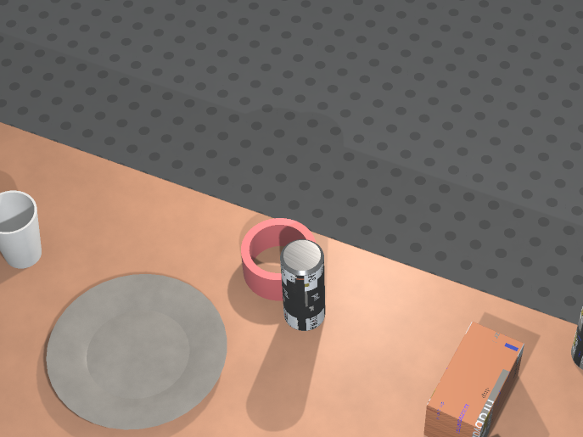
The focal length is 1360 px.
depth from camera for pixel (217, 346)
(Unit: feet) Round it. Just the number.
6

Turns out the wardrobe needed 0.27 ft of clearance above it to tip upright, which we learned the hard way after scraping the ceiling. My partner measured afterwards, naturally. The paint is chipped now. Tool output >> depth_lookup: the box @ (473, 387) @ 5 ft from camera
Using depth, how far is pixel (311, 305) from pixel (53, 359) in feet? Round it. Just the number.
1

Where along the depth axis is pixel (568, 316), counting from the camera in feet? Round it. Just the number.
9

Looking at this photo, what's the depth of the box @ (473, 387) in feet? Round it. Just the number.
5

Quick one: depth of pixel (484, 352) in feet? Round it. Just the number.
5

